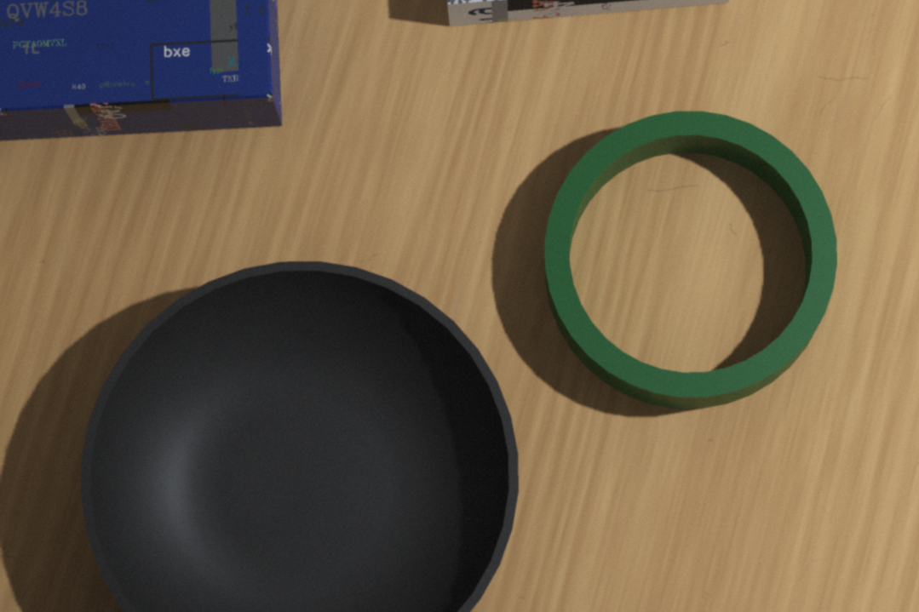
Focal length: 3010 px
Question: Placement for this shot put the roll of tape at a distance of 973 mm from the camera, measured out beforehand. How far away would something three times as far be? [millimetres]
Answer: 2919

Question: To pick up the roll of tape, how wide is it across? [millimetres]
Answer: 93

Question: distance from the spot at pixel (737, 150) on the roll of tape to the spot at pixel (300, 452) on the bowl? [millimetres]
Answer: 171

